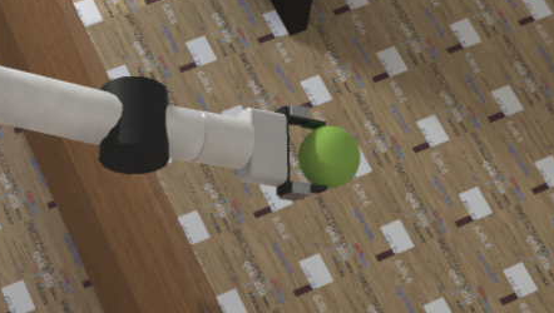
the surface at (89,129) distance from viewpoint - 1.27 m
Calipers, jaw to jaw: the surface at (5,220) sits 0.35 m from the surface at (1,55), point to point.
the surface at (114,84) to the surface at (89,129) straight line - 0.06 m
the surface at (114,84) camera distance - 1.25 m
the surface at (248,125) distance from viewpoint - 1.31 m
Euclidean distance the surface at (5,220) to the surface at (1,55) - 0.35 m
